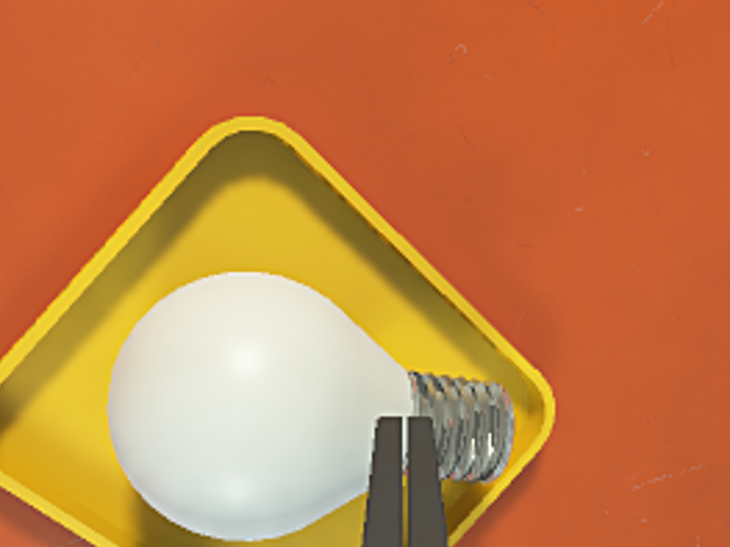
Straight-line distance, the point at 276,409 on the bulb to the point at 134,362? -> Measured in 3D, the distance from the point at 276,409 on the bulb to the point at 134,362 is 31 millimetres.
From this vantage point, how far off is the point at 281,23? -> The depth of the point at 281,23 is 199 millimetres.
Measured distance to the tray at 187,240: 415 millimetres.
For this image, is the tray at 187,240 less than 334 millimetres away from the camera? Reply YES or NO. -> NO
